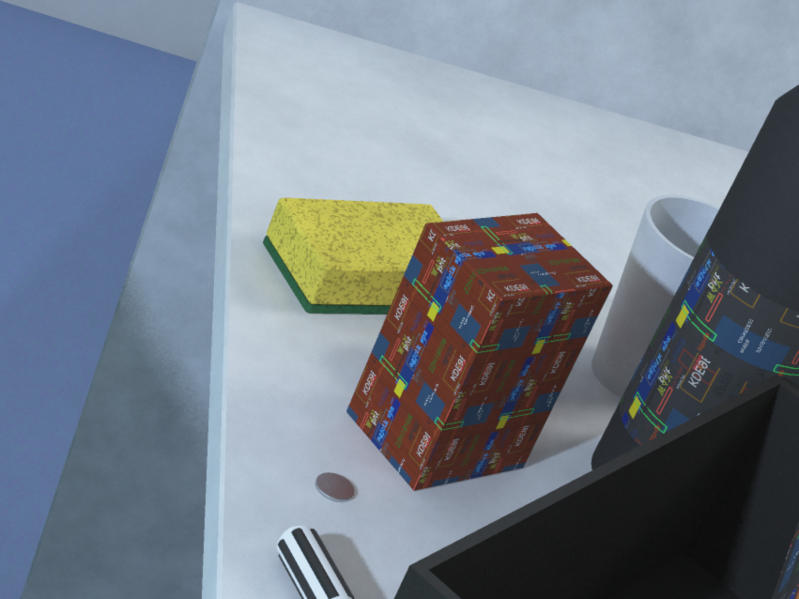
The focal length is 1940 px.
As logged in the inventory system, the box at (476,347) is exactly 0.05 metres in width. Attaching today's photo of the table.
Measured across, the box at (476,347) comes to 0.05 metres.
